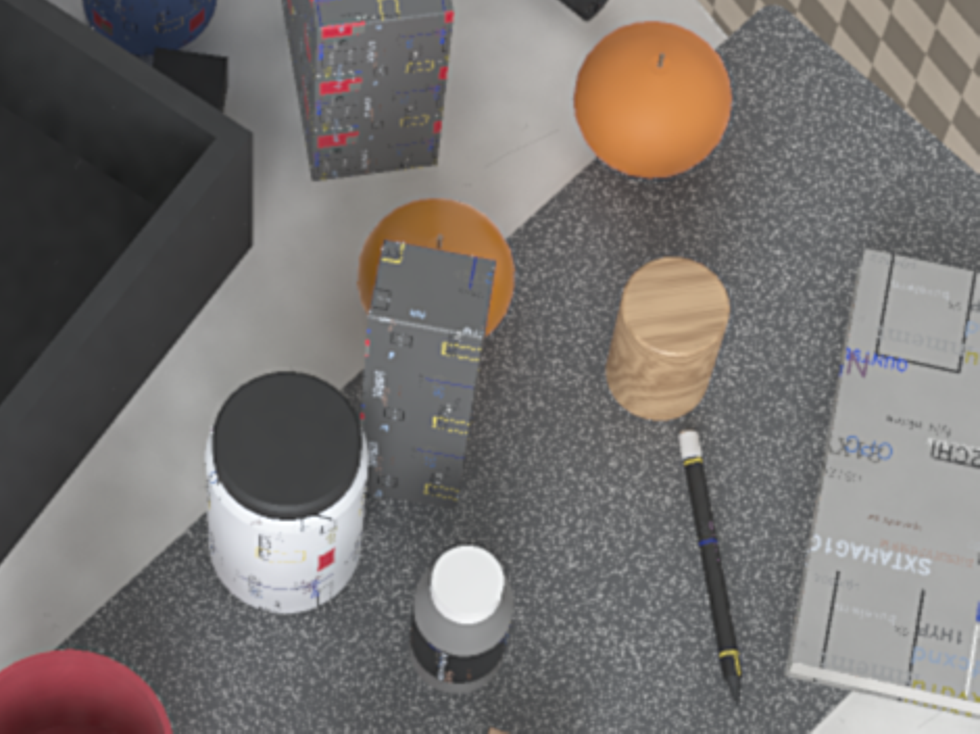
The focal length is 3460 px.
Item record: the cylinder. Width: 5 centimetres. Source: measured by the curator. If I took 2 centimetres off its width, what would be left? Going by the figure you gave, it's 3 centimetres.
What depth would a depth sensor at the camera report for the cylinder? Depth: 162 centimetres.
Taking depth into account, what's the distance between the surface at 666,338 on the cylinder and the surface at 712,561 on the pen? I get 12 centimetres.
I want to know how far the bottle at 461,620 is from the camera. Depth: 155 centimetres.
